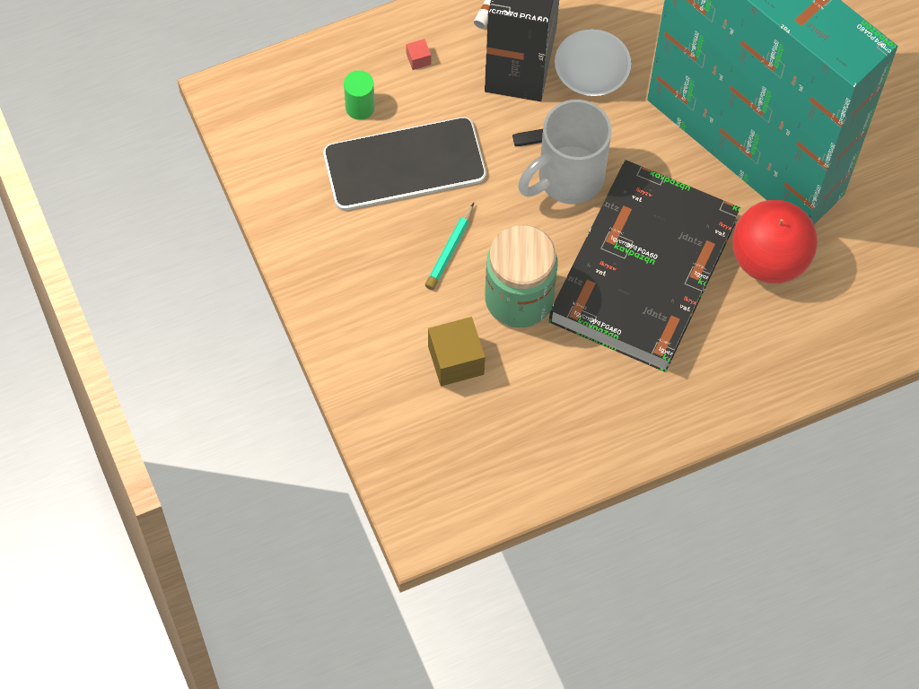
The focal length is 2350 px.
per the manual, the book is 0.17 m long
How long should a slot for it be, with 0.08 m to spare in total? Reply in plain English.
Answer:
It works out to 0.25 m.
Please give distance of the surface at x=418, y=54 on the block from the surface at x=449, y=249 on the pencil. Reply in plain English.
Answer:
In the real scene, the surface at x=418, y=54 on the block and the surface at x=449, y=249 on the pencil are separated by 0.2 m, point to point.
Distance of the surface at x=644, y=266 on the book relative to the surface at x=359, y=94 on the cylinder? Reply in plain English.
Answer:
The 3D distance between the surface at x=359, y=94 on the cylinder and the surface at x=644, y=266 on the book comes to 0.31 m.
